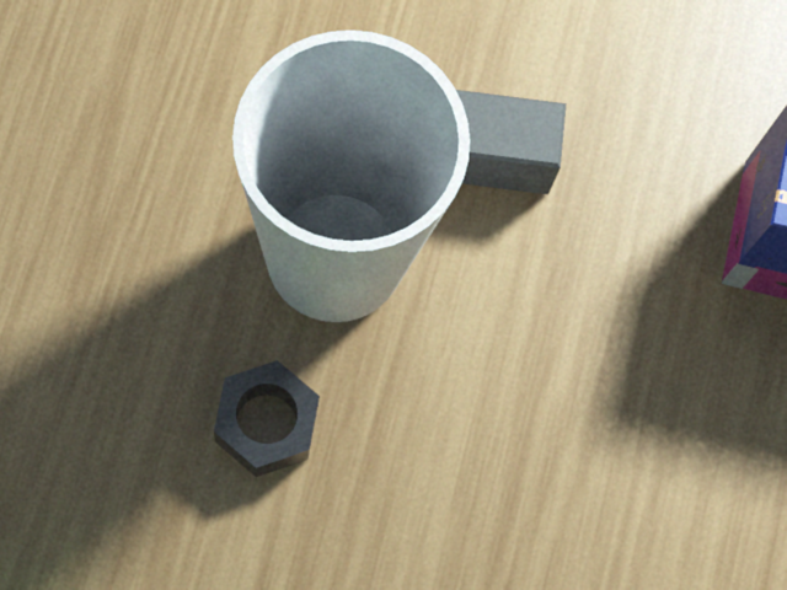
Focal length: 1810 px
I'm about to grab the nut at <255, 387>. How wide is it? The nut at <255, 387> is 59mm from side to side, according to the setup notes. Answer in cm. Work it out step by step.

True size = 5.9 cm (given)
There's nothing to calculate: the width is 5.9 cm.
